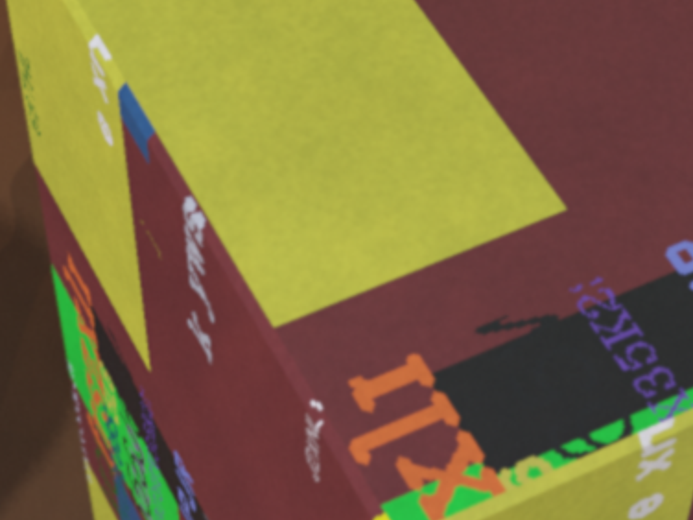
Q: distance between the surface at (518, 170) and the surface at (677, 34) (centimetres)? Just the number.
2
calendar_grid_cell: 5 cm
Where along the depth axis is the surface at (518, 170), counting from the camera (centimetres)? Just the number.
17
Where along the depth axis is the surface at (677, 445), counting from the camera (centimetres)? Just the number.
16
